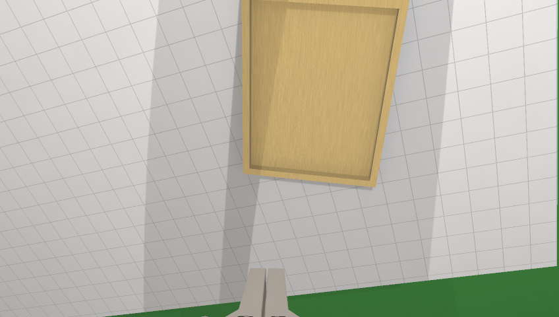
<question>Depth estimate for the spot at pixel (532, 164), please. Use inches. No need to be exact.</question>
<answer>roughly 16 inches</answer>
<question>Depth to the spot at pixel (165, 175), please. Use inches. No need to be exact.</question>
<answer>roughly 19 inches</answer>
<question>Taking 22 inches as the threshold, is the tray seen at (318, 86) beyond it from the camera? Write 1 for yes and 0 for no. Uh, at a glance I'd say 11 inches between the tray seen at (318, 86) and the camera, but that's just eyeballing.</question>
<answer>0</answer>
